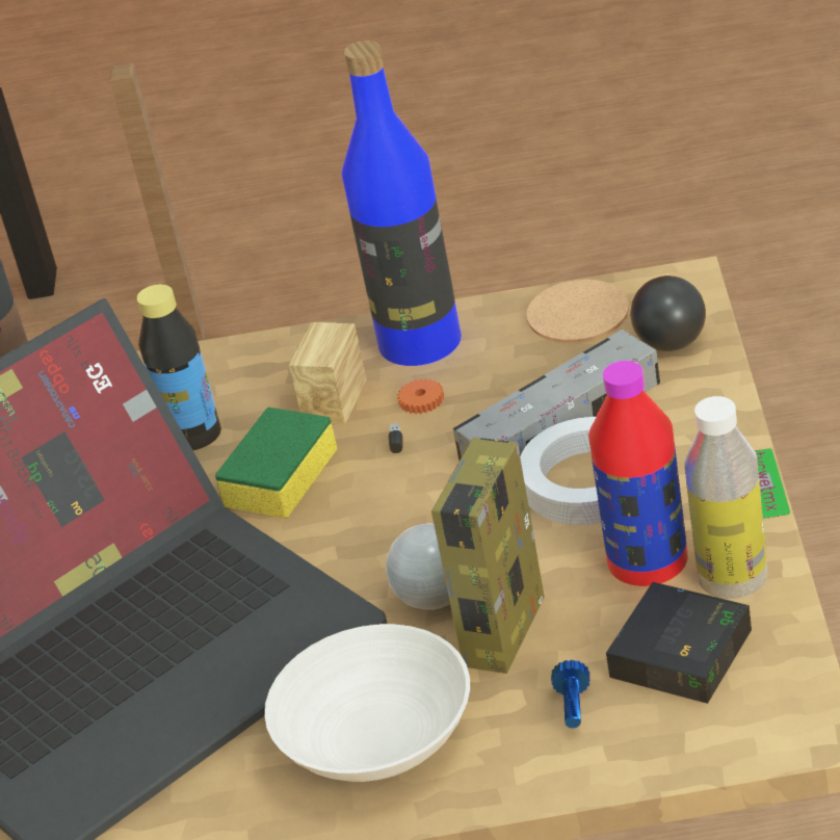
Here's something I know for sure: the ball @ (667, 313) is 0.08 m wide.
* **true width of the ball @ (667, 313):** 0.08 m.
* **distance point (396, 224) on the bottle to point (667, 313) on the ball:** 0.3 m.
